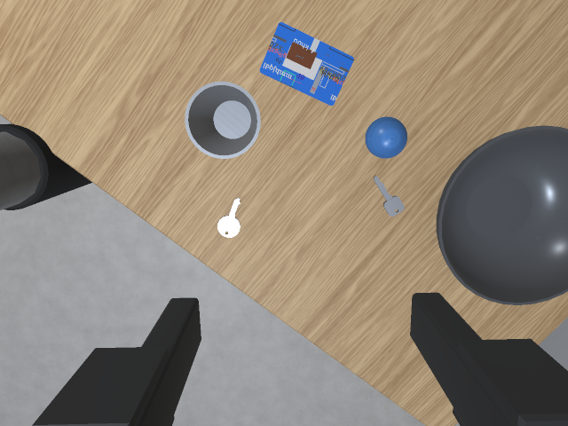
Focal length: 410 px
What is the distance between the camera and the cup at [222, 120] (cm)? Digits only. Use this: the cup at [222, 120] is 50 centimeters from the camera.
50

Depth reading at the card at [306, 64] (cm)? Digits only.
49.1

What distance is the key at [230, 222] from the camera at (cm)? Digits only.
53.1

